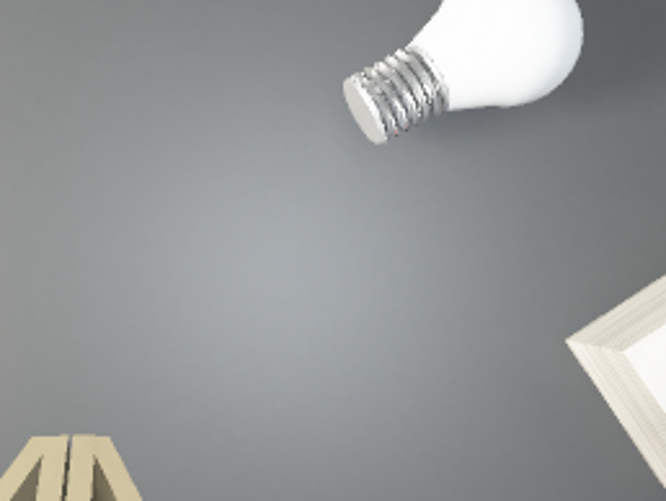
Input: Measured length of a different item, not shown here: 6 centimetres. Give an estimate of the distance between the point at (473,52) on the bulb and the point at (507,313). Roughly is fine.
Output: 6 centimetres.
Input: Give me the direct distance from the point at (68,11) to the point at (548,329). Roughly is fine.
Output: 13 centimetres.
